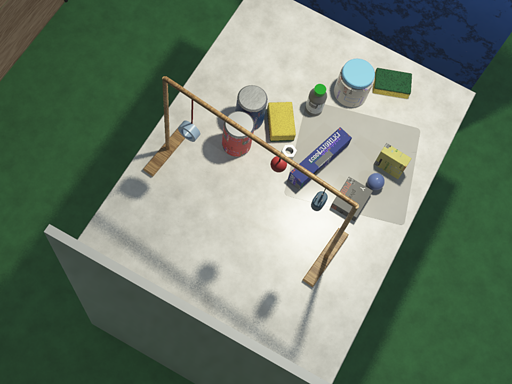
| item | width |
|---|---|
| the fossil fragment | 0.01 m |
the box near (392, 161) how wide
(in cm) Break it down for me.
Distance ≈ 183.2 cm
Endpoints: (380, 153), (405, 169)
Size in pixels = √((405 − 380)² + (169 − 153)²) = 30 px
Focal length ≈ 750 px
True size = distance × size in pixels / focal length = 183.2 × 30 / 750 = 7.3 cm
